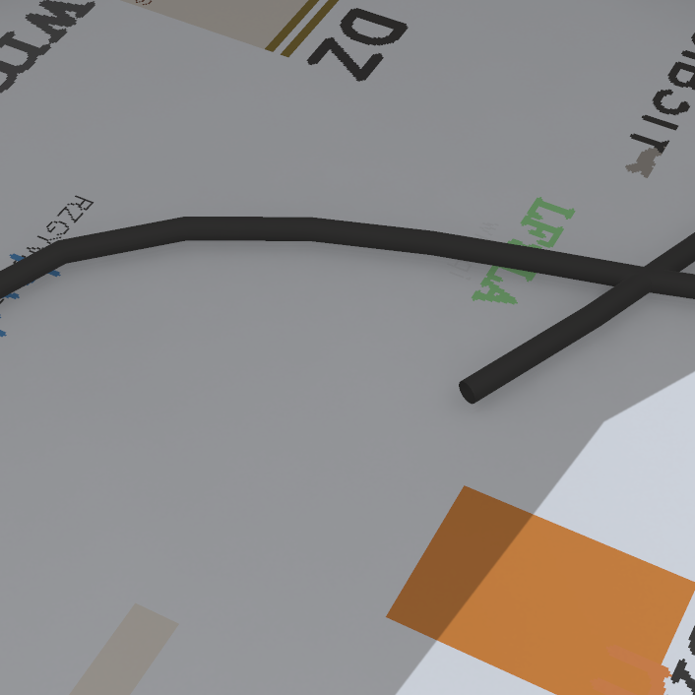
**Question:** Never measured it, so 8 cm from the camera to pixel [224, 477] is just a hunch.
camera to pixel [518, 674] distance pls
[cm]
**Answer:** about 25.8 cm

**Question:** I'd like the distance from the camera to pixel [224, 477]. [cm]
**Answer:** about 28.5 cm

